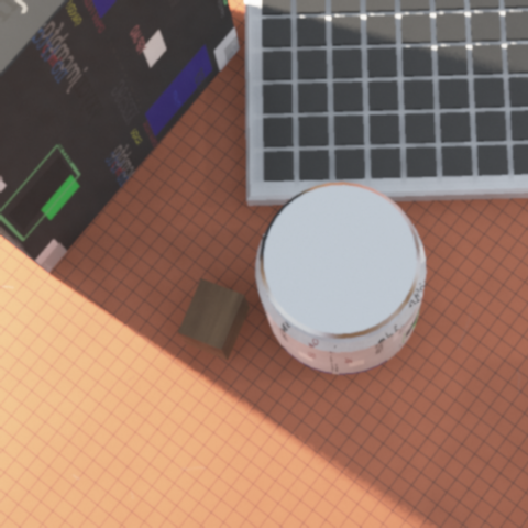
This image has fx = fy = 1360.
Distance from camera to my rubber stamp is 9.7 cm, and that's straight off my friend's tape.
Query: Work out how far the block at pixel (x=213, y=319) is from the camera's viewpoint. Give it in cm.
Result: Close to 68.8 cm.
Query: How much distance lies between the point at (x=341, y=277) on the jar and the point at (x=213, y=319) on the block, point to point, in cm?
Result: Around 9 cm, point to point.
